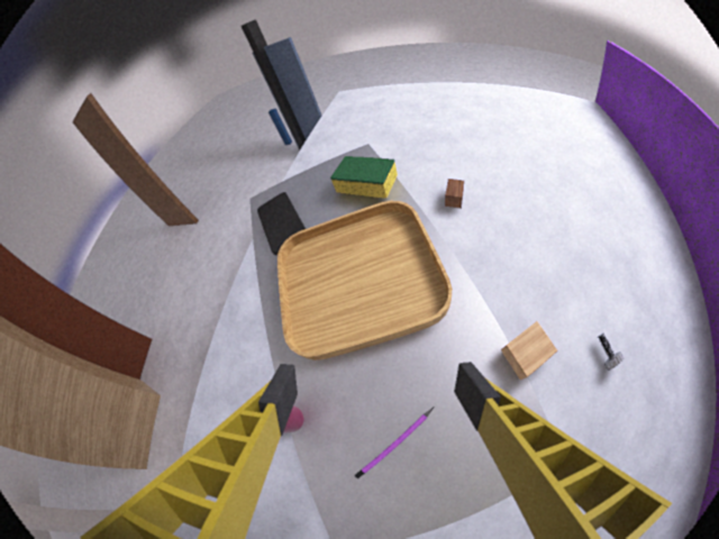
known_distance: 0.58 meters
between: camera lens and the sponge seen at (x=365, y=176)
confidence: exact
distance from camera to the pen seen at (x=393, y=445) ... 0.34 meters
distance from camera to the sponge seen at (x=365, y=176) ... 0.58 meters
